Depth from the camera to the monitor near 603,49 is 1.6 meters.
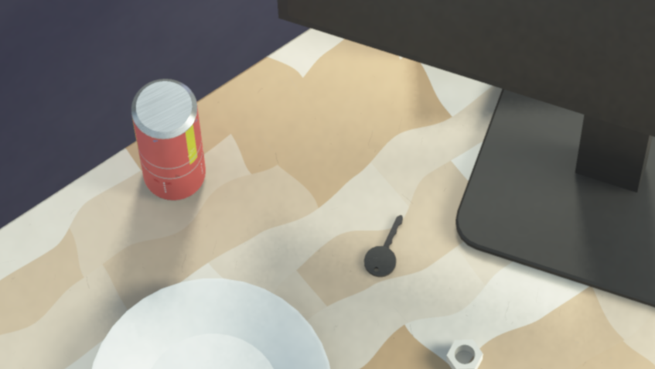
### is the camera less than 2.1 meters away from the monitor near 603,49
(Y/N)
Y

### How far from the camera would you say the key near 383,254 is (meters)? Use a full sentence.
Seen from the camera, the key near 383,254 lies at a depth of 1.77 meters.

